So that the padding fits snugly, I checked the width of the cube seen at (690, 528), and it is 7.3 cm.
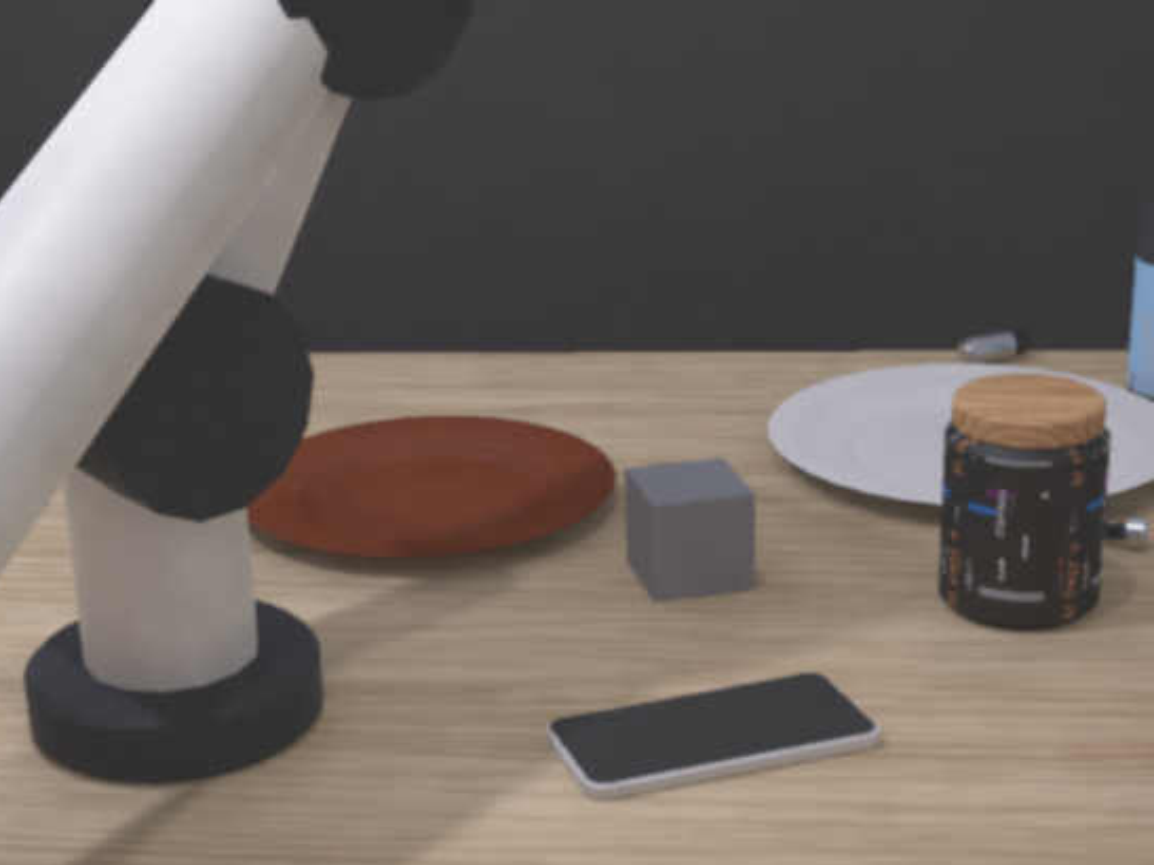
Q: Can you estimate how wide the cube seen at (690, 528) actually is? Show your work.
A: True span = 7.3 cm (as stated)
There's nothing to calculate: the width is 7.3 cm.
